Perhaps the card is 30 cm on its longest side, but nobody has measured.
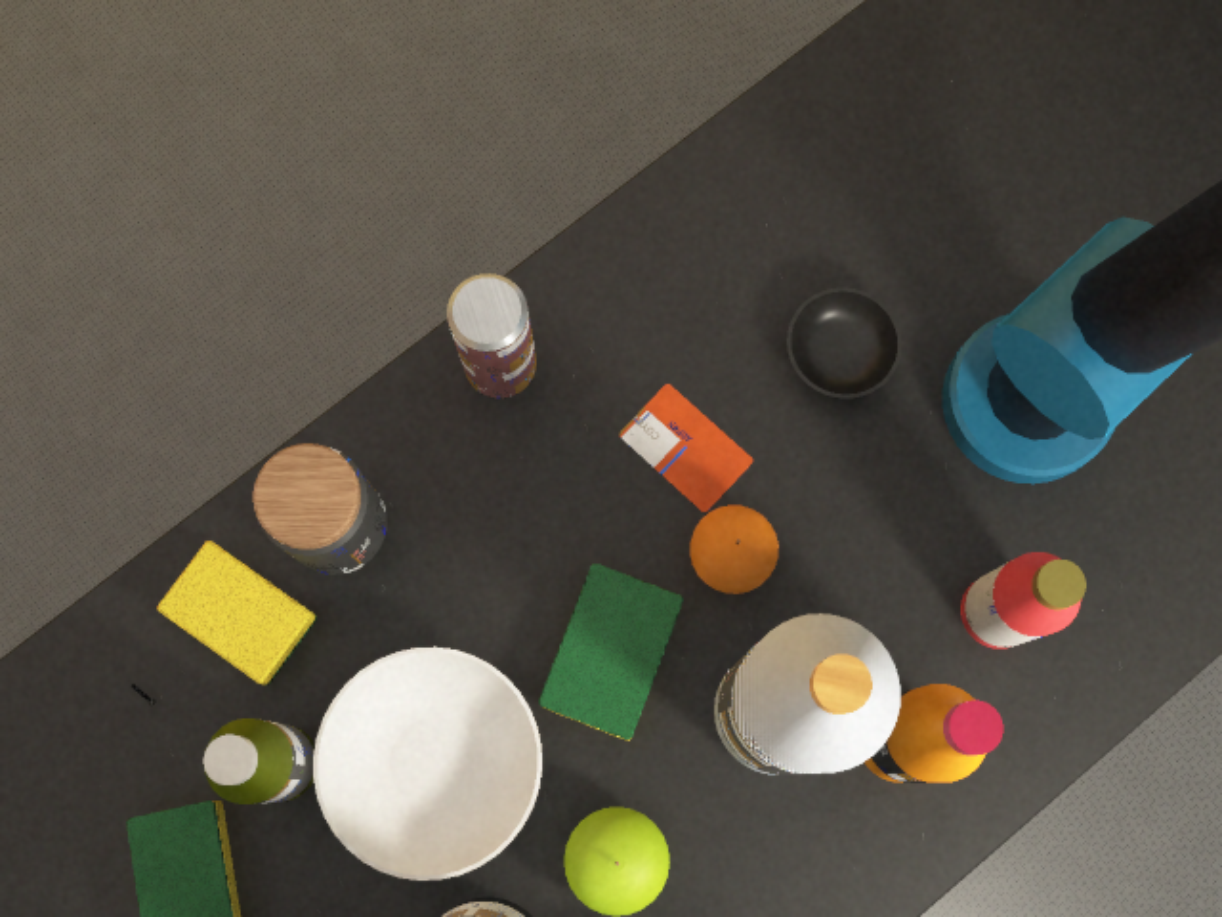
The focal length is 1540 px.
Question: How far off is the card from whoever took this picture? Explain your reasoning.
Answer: Actual span ~ 8.4 cm
Edge pixels: (643, 409), (728, 486)
Span in the image = sqrt((728 - 643)**2 + (486 - 409)**2) = 115 px
Distance = focal length * actual span / span in the image = 1540 * 8.4 / 115 = 112.5 cm
